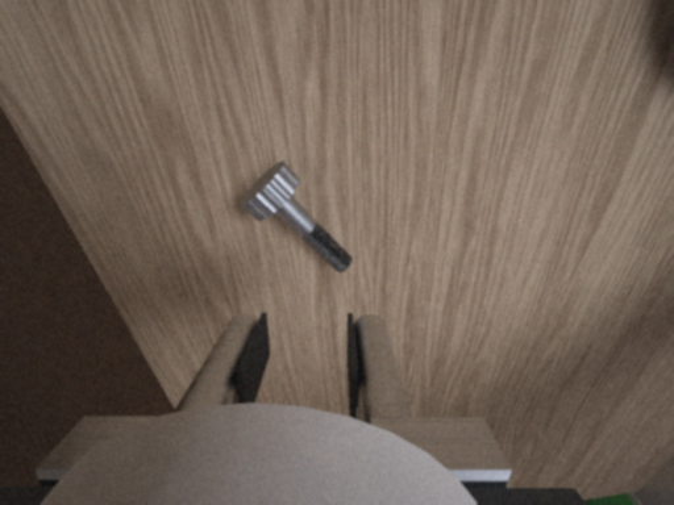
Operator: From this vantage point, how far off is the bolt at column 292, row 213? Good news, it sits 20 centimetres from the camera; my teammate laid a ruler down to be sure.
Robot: 20 centimetres
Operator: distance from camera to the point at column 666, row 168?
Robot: 24.1 centimetres
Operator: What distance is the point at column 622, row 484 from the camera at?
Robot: 56.7 centimetres
